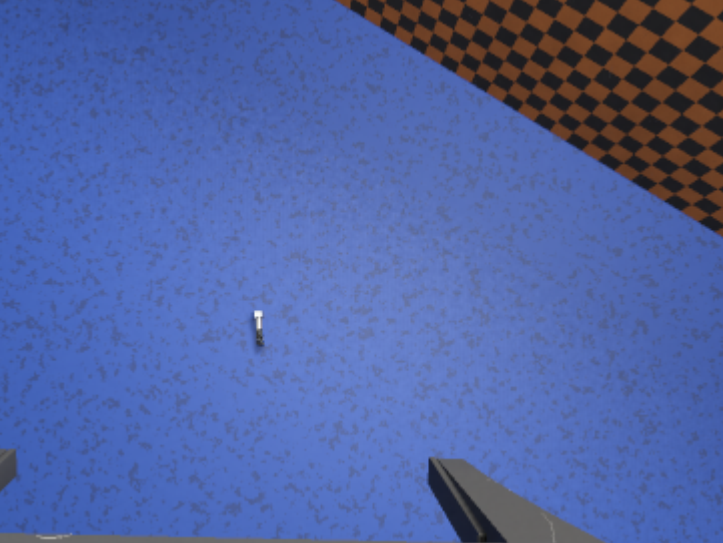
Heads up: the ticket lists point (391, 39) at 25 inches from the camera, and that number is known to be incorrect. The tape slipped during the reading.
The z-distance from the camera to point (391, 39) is 16 inches.
